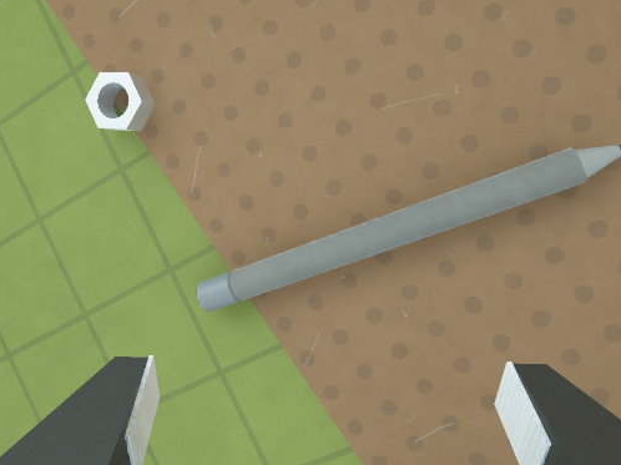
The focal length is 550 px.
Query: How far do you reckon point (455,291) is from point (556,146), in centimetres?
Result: 5.2
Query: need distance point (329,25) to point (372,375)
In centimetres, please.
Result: 11.6
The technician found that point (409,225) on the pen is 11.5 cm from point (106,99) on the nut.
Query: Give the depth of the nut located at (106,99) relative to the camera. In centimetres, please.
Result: 19
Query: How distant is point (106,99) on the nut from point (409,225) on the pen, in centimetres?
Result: 11.5
